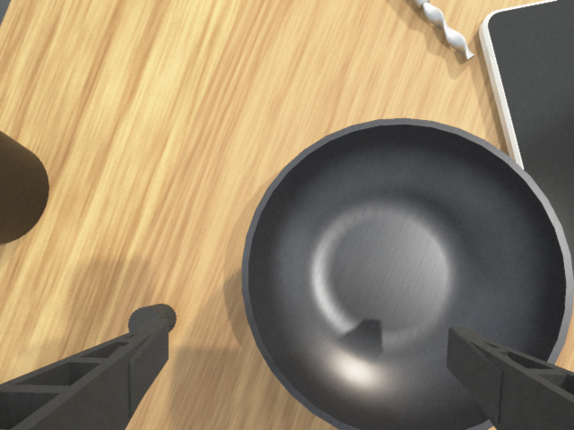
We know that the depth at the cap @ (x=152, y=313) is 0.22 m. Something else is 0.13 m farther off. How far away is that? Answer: 0.35 m
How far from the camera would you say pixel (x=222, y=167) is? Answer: 0.254 m
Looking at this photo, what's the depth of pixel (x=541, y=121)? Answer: 0.23 m
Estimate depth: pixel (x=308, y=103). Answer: 0.254 m
